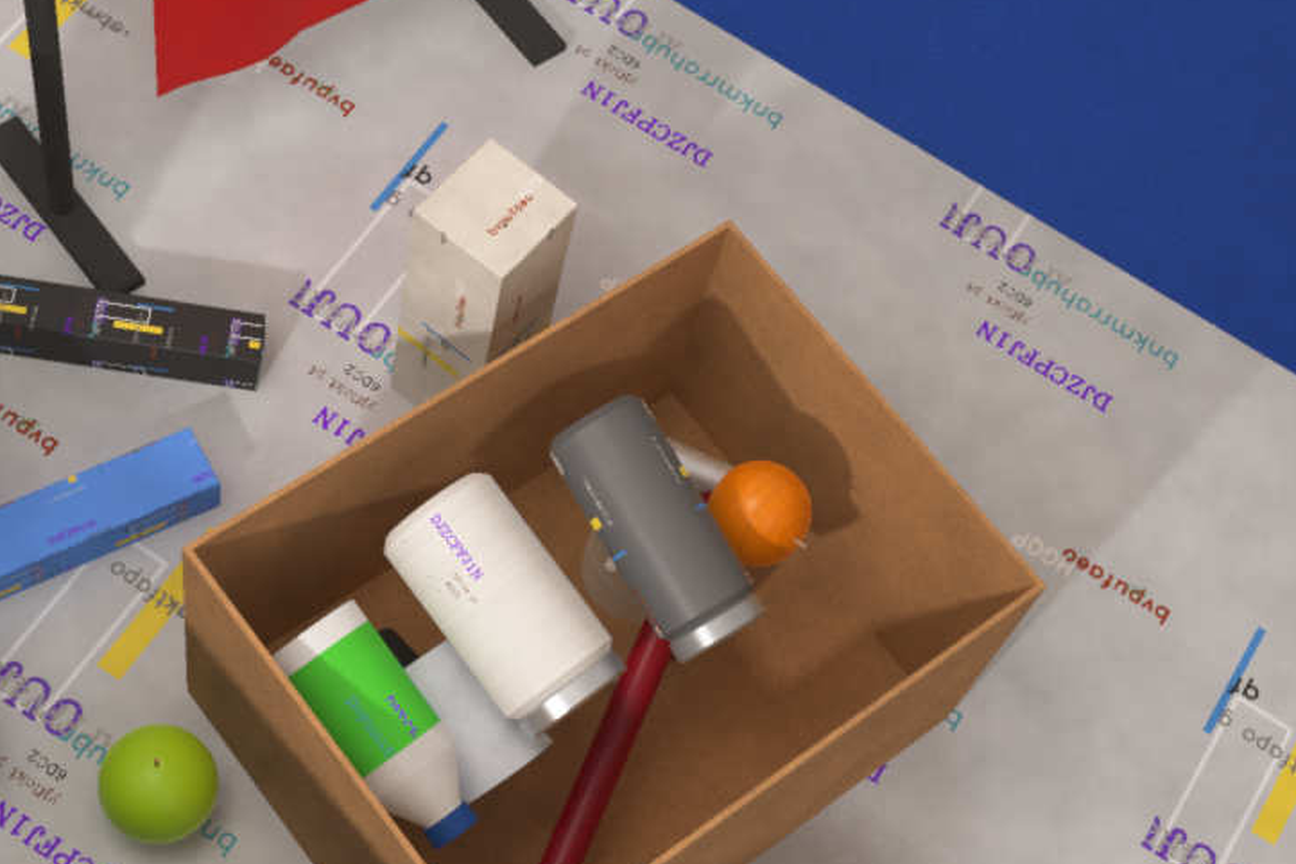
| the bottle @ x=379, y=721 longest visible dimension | 14 cm |
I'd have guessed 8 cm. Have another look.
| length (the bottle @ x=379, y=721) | 14 cm |
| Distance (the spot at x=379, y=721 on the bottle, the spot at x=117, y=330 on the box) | 40 cm |
